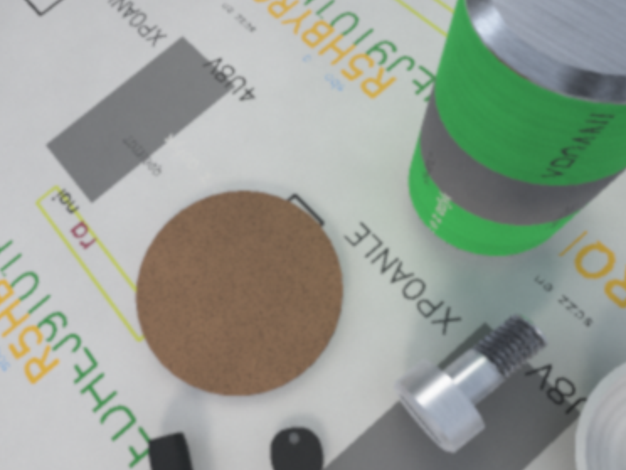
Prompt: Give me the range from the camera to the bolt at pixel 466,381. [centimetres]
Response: approximately 20.6 centimetres

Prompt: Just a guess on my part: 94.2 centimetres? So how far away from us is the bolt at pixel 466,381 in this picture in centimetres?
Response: approximately 20.6 centimetres

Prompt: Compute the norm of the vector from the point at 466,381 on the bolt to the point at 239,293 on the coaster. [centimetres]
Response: approximately 9.5 centimetres

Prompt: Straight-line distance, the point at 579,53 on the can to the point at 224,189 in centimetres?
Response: approximately 16.3 centimetres

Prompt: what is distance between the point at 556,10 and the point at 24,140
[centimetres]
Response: approximately 24.8 centimetres

